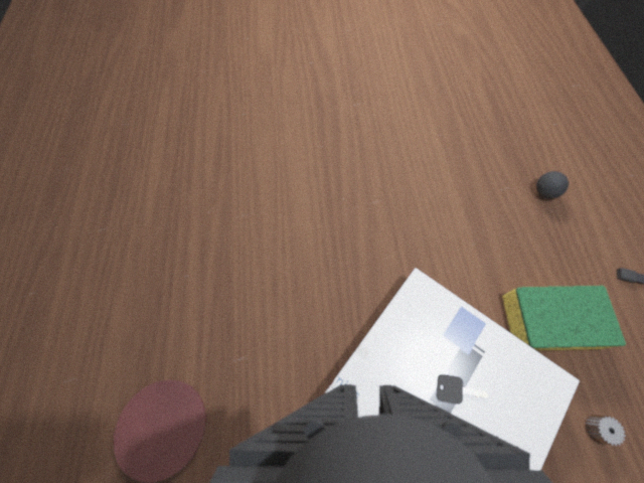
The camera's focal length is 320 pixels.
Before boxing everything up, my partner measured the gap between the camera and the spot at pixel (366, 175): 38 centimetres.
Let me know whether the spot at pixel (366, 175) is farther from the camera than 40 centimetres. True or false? false
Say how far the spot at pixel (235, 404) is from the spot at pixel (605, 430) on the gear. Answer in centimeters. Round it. approx. 31 centimetres
